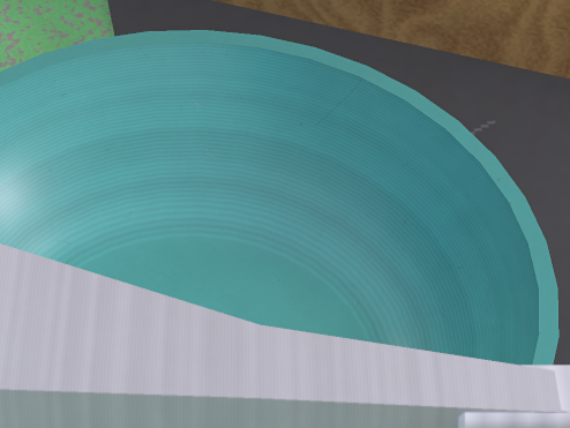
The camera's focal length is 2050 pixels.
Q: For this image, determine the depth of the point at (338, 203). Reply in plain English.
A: Somewhere near 349 millimetres.
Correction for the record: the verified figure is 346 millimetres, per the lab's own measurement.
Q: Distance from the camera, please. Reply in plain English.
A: Using the given value, 346 millimetres.
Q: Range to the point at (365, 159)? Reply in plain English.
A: The depth is 344 millimetres.
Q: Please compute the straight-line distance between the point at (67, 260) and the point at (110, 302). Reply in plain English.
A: It comes to 146 millimetres.
